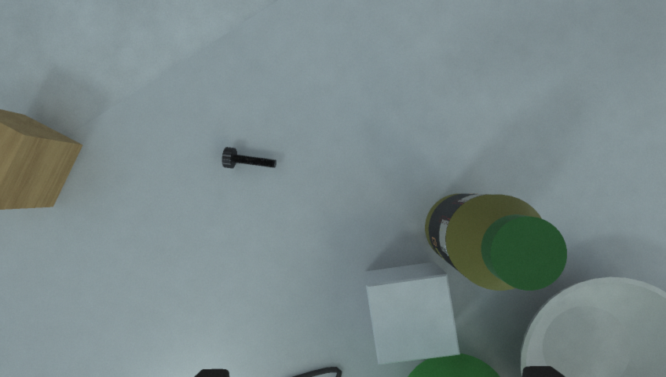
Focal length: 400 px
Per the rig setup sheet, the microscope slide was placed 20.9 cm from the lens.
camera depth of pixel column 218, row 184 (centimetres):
28.4
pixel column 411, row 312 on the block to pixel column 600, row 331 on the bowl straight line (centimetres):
13.4
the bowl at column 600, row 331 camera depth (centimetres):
26.1
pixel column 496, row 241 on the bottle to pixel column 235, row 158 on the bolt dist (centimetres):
17.9
